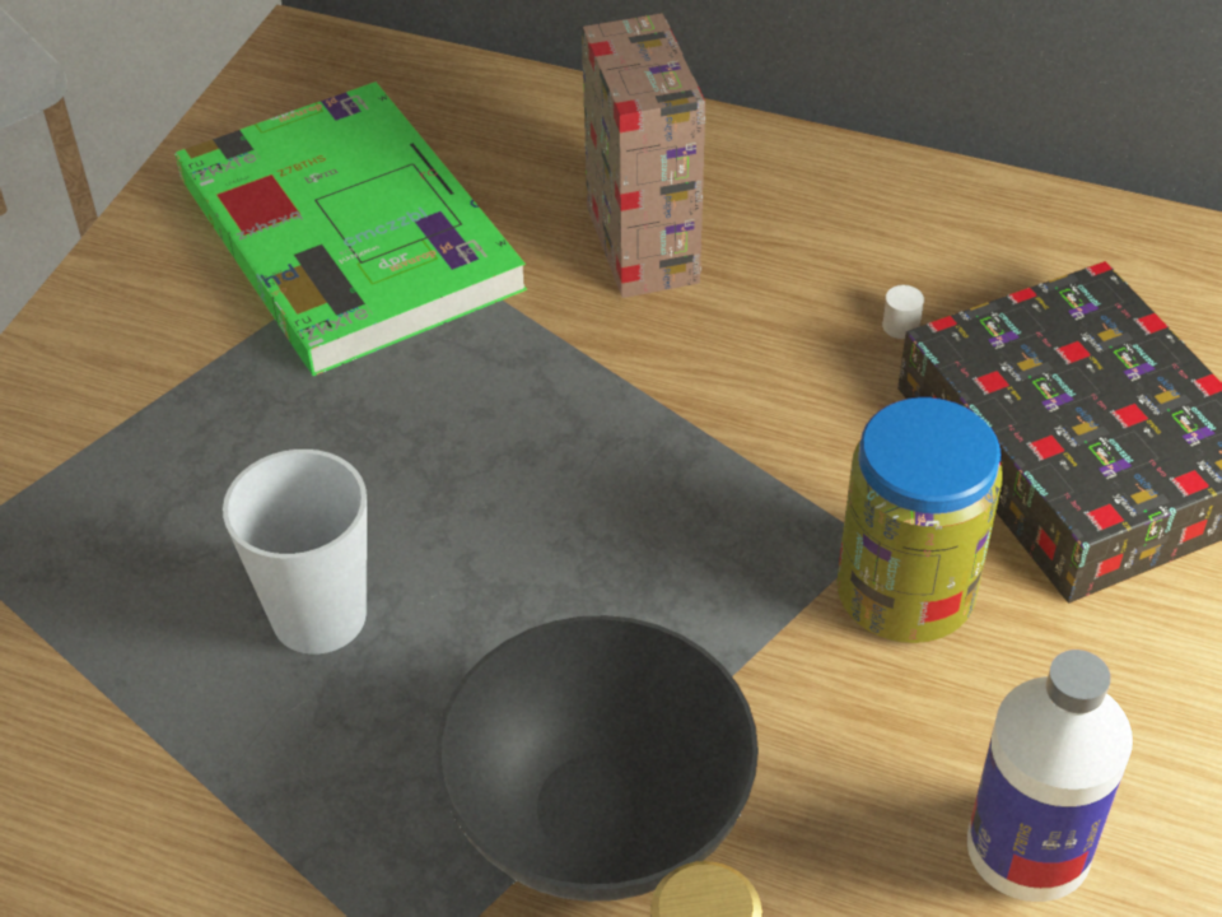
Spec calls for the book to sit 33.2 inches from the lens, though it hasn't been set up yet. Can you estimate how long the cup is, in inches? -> 4.9
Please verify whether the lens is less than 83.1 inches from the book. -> yes
